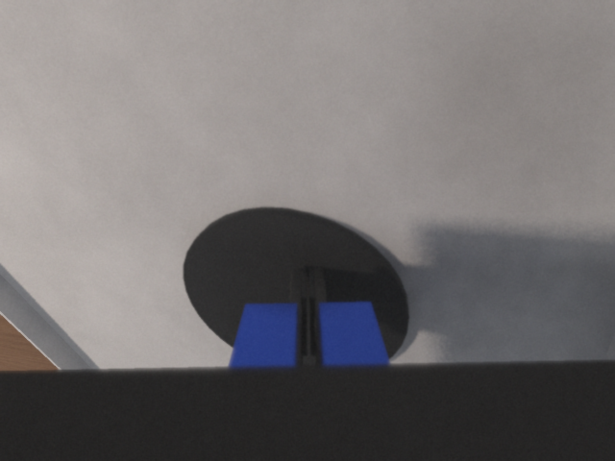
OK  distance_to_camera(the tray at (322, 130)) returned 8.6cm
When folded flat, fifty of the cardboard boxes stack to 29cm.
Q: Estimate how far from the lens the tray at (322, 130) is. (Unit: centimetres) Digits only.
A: 8.6
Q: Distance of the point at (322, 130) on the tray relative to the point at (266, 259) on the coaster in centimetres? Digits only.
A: 4.8
